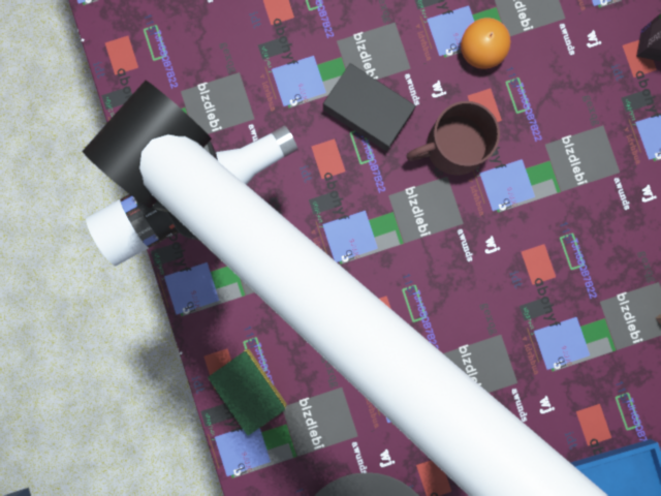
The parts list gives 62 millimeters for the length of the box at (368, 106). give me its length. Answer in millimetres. 62 mm
